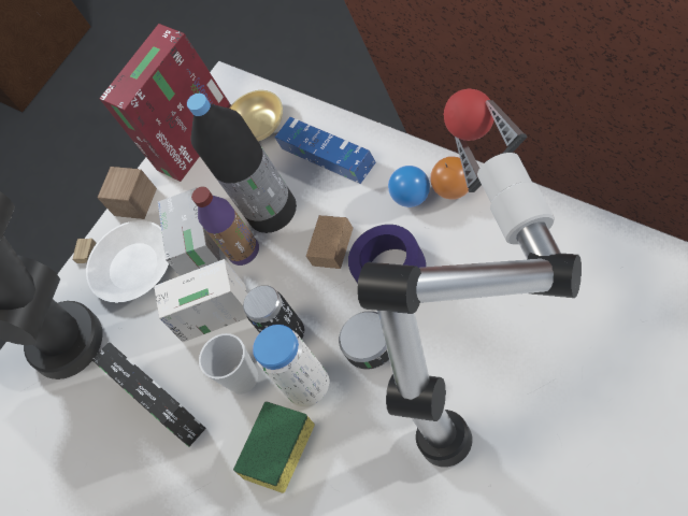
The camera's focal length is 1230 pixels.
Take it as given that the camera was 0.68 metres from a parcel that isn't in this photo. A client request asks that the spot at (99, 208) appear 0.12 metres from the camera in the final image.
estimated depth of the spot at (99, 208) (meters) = 3.14
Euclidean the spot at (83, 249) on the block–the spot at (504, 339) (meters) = 0.77
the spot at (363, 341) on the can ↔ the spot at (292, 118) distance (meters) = 0.46
